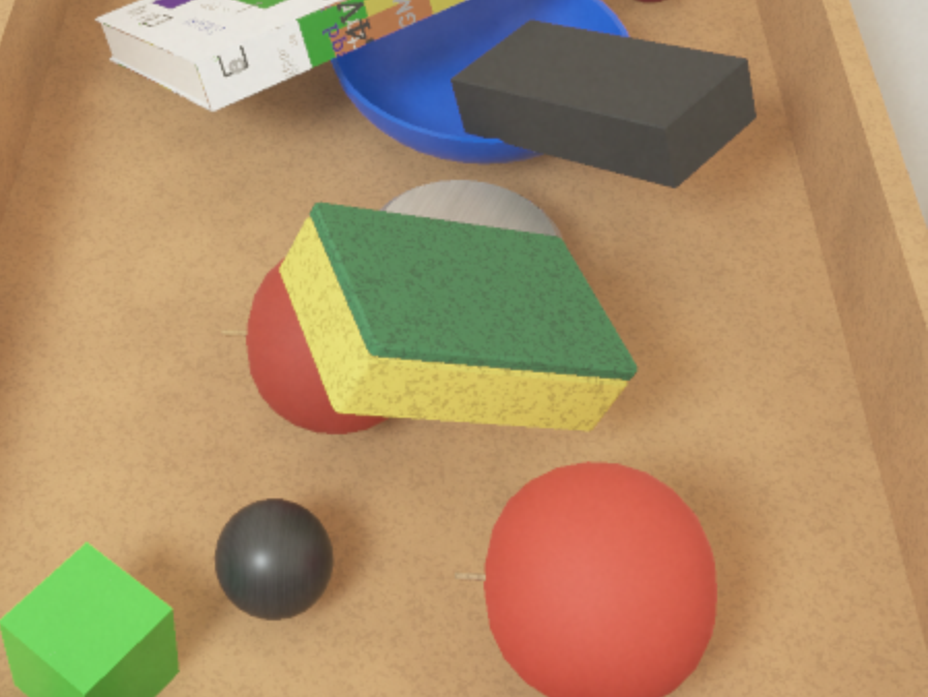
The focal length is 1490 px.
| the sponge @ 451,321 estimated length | 0.12 m. |
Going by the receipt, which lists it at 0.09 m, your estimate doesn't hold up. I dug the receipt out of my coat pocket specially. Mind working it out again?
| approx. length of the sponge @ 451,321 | 0.09 m. |
